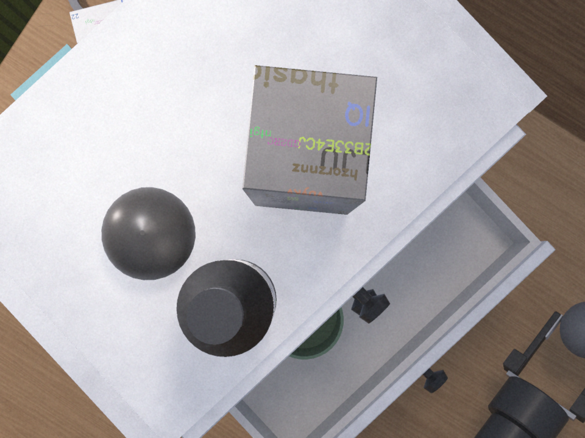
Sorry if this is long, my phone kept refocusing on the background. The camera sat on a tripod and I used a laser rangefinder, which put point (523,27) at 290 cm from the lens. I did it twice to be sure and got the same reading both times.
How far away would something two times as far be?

580 cm

